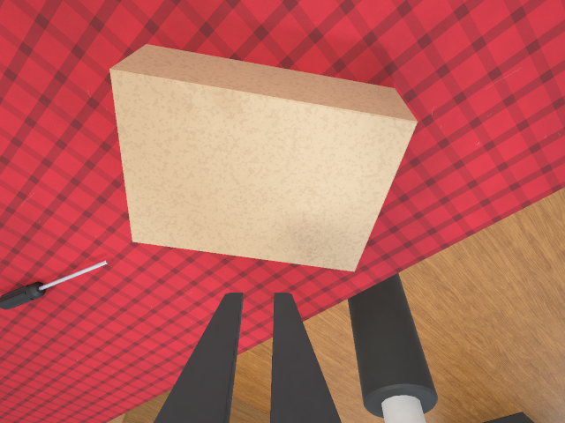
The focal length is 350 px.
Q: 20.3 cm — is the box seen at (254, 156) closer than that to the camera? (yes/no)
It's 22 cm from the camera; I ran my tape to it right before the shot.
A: No
